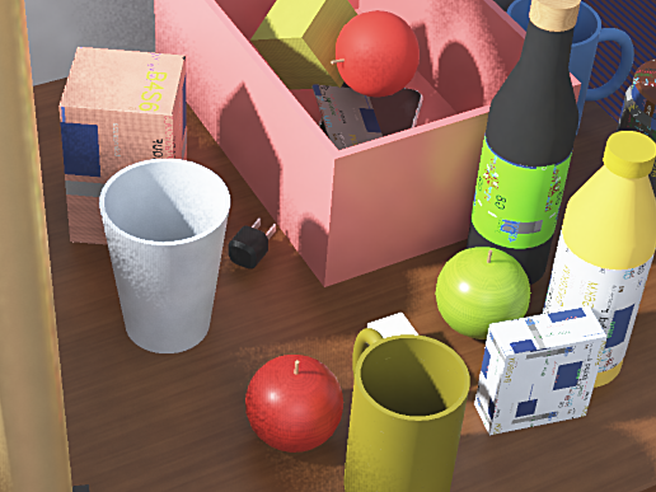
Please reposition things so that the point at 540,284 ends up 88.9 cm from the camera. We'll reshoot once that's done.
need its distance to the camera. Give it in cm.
107.1 centimetres
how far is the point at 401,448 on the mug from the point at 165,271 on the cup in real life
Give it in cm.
19.3 centimetres
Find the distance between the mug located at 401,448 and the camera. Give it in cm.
85.5 centimetres
